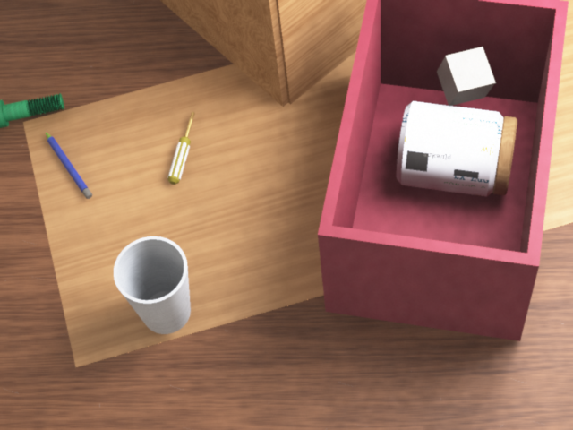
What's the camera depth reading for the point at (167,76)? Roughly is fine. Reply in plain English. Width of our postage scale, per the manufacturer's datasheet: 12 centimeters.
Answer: Approximately 141 centimeters.
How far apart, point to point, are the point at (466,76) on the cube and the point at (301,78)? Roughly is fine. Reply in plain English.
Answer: 21 centimeters or so.
